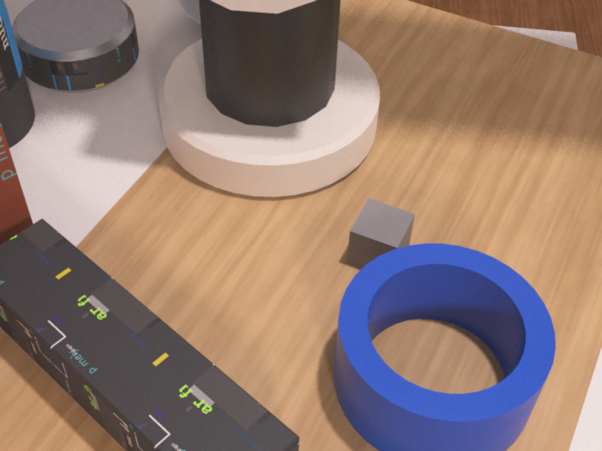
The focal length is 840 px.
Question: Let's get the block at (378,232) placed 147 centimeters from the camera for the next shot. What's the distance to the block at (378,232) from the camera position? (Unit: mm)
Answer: around 468 mm

